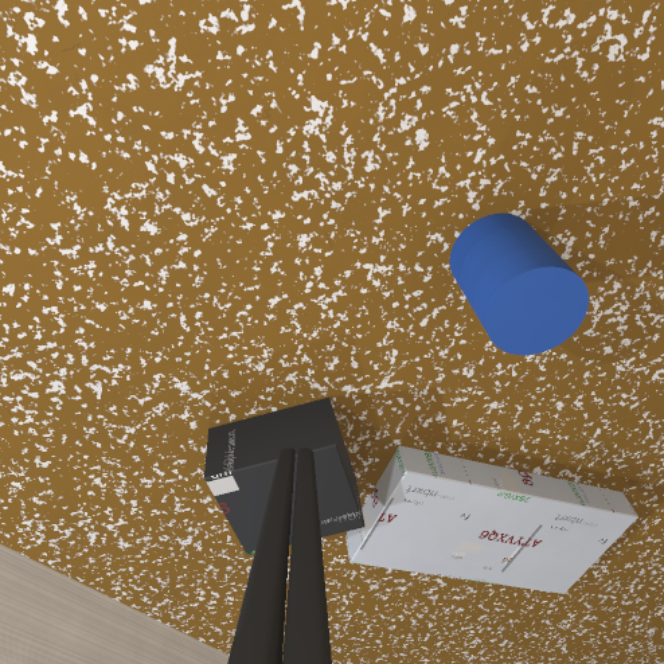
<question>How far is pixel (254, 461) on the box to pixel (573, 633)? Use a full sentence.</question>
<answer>The distance from pixel (254, 461) on the box to pixel (573, 633) is 0.4 meters.</answer>
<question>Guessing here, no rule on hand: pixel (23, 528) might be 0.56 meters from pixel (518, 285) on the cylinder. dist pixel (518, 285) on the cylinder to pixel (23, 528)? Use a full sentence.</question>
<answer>As the crow flies, pixel (518, 285) on the cylinder to pixel (23, 528) is 0.35 meters.</answer>
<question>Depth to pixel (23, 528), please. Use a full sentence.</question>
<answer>The depth at pixel (23, 528) is 0.39 meters.</answer>
